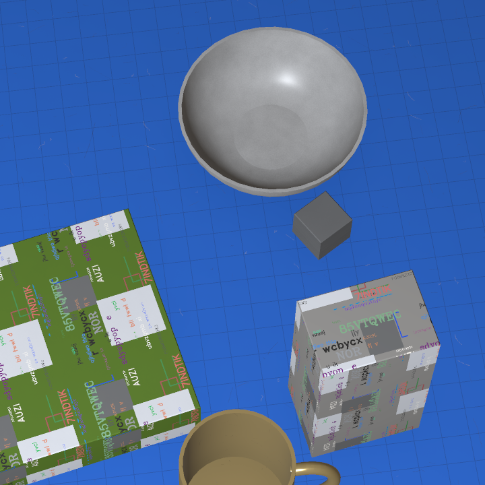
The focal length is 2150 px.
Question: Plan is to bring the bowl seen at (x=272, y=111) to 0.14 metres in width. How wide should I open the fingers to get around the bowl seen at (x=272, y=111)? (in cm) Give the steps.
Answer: Distance ≈ 182.3 cm
Edge pixels: (193, 153), (353, 67)
Span in pixels = √((353 - 193)² + (153 - 67)²) = 182 px
Physical span = distance · span in pixels / focal length = 182.3 · 182 / 2150 = 15.4 cm
